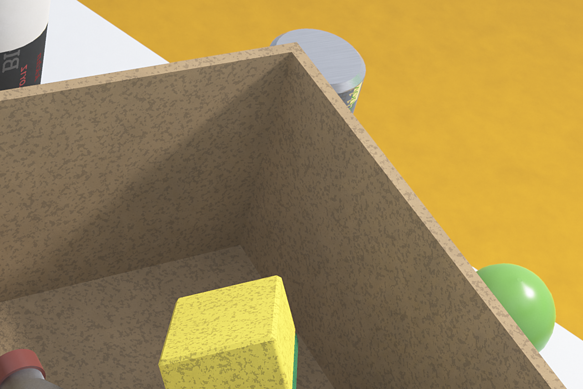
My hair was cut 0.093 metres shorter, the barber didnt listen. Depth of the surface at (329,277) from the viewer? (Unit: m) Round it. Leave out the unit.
0.88
